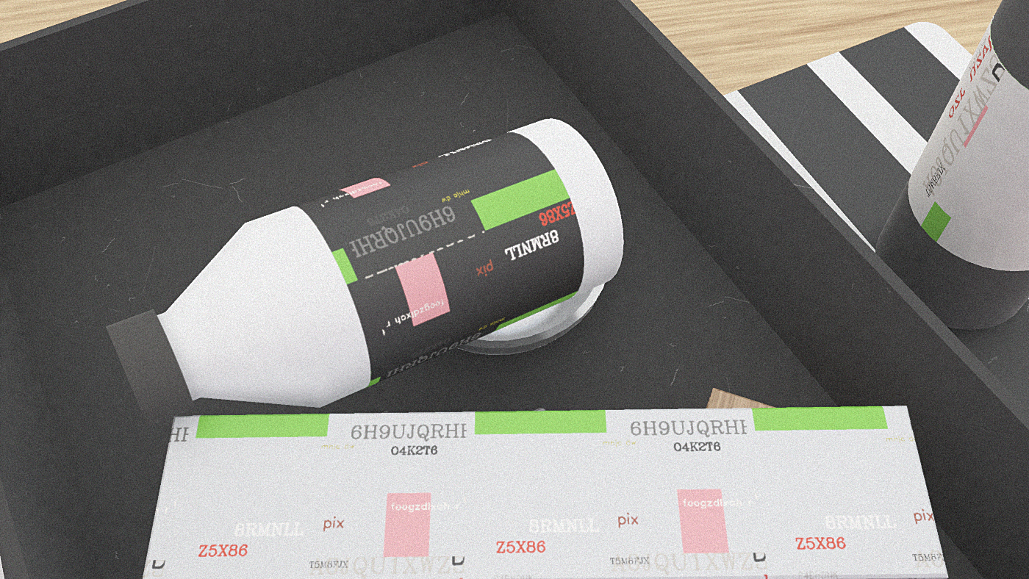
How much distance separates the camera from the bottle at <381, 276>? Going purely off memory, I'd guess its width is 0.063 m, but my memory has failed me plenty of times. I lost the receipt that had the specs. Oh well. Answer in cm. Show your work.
Physical span ~ 5.6 cm
Endpoints: (332, 192), (406, 369)
Span in pixels = sqrt((406 - 332)**2 + (369 - 192)**2) = 192 px
Focal length ~ 950 px
Distance = focal length * physical span / span in pixels = 950 * 5.6 / 192 = 27.7 cm
